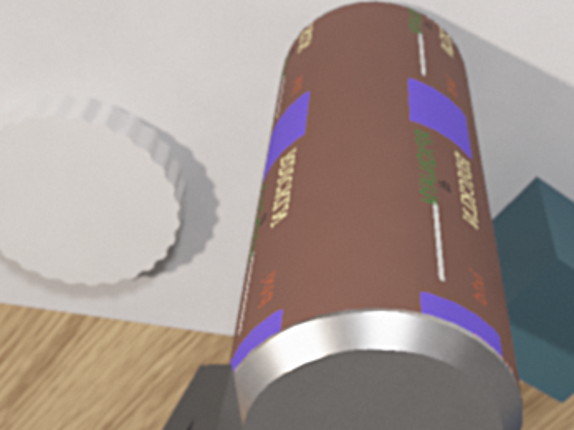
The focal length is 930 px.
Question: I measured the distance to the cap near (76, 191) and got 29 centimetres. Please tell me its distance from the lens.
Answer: 29 centimetres

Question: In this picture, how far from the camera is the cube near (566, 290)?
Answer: 26 centimetres

